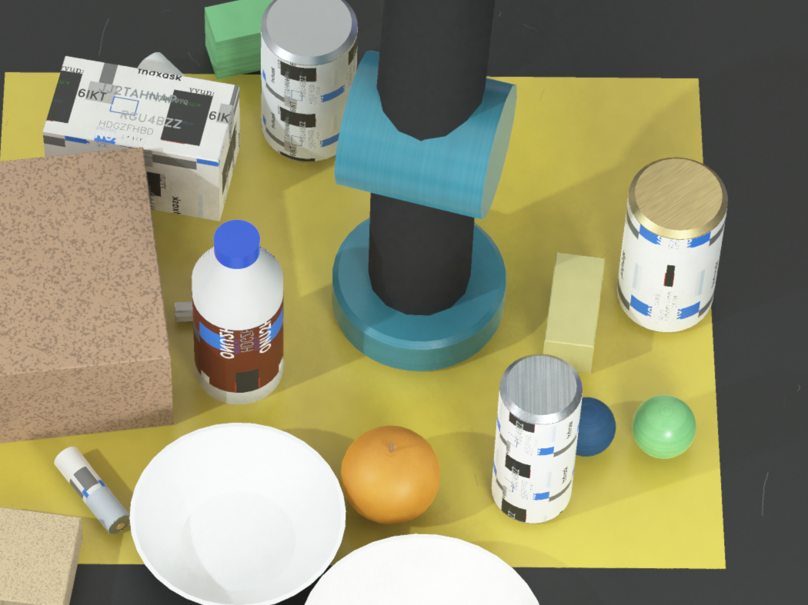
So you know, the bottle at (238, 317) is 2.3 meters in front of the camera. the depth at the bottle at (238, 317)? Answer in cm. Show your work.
Depth = 230.0 cm (your figure)
Answer: 230.0 cm
